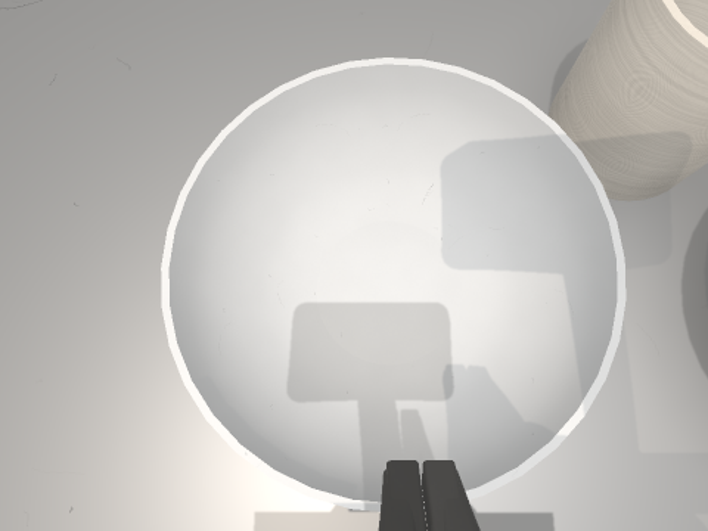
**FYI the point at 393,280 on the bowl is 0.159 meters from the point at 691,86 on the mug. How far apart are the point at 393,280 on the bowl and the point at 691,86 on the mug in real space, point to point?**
0.159 meters

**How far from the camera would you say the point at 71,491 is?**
0.282 meters

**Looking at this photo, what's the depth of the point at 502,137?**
0.263 meters

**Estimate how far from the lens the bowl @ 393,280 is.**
0.293 meters

